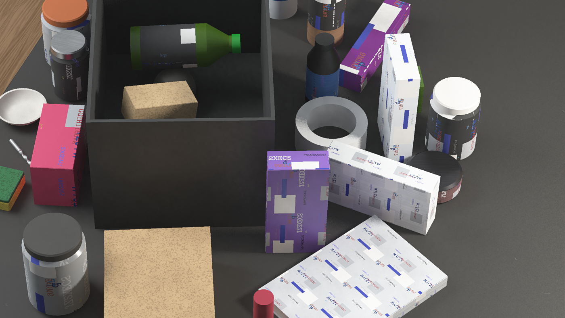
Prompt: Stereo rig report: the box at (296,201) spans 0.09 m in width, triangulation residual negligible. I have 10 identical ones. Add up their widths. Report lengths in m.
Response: 0.9 m.

